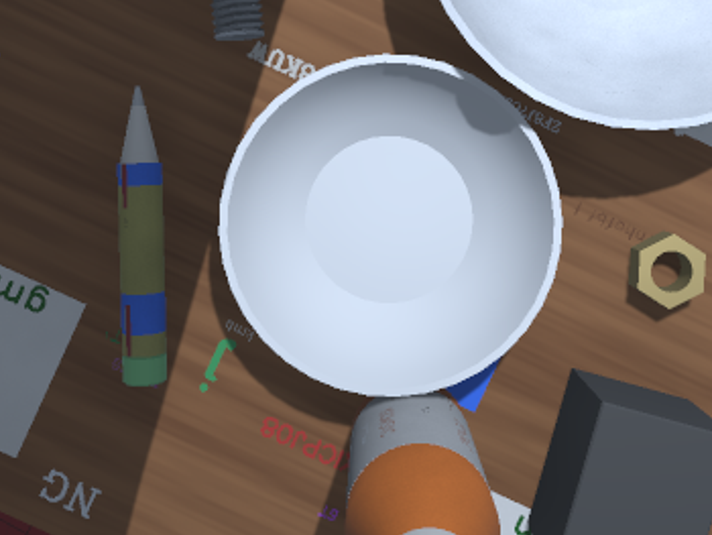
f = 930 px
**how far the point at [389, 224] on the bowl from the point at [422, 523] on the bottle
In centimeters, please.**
14 cm

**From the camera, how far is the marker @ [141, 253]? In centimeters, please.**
36 cm

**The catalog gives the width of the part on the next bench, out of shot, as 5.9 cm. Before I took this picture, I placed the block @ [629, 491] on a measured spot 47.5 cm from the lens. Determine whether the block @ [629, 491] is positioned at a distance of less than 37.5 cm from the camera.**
No

